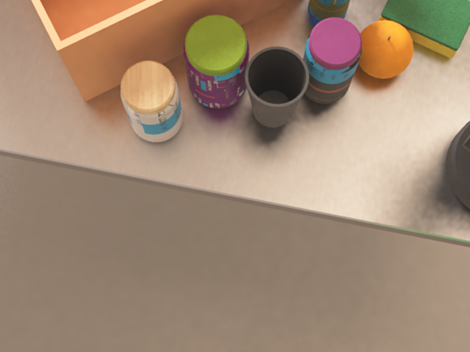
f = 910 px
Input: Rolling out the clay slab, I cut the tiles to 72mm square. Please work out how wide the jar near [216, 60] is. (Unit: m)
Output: 0.068
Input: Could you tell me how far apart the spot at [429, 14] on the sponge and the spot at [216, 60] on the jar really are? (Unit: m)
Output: 0.283
